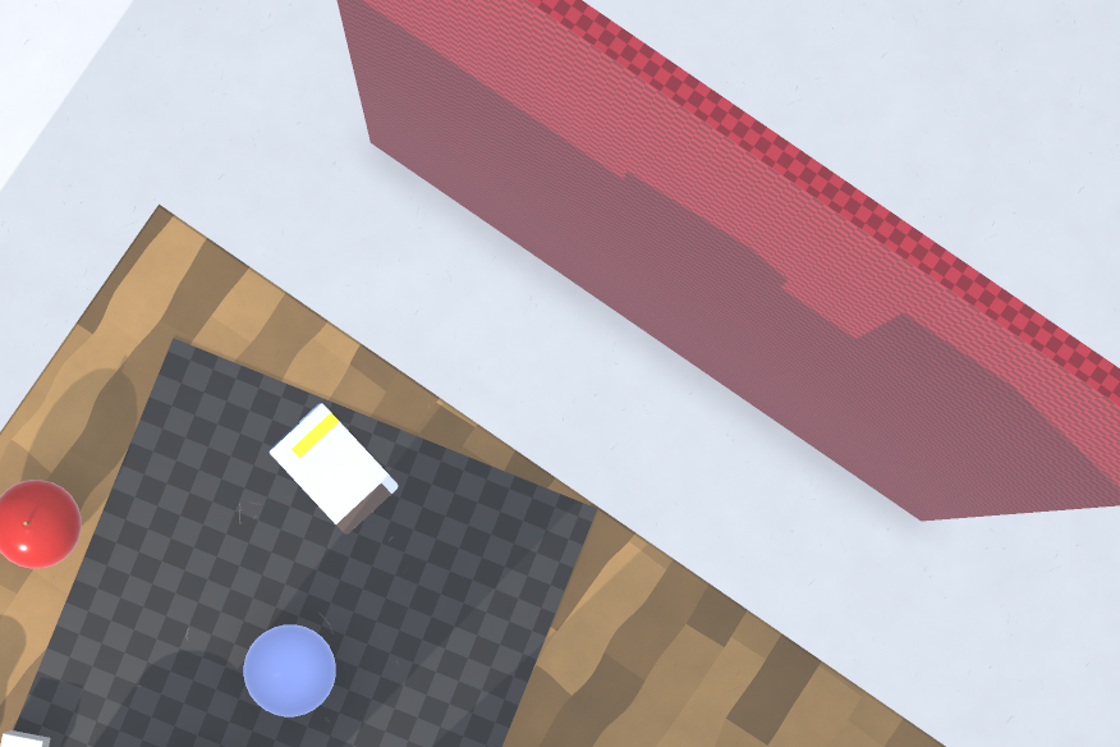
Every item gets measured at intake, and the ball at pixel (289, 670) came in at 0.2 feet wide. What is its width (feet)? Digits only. 0.2
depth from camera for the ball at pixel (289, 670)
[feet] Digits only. 5
